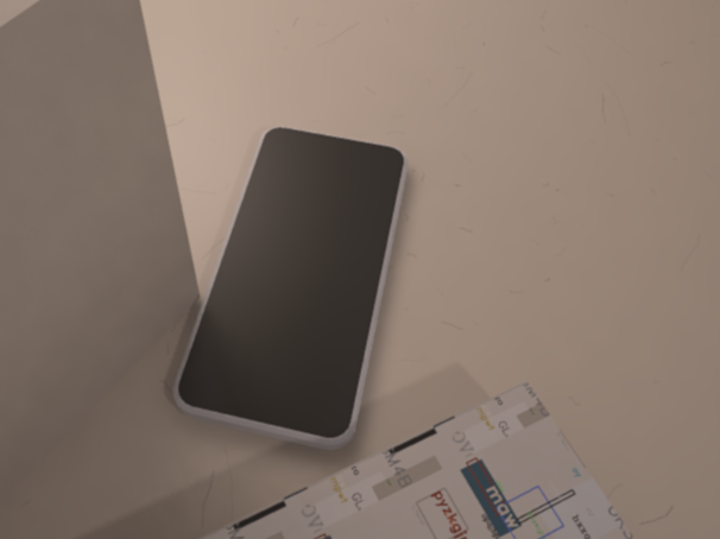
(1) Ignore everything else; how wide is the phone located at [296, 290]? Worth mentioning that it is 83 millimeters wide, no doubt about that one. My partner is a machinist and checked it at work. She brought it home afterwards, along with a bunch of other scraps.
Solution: 83 millimeters
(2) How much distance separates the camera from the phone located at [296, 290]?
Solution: around 382 millimeters
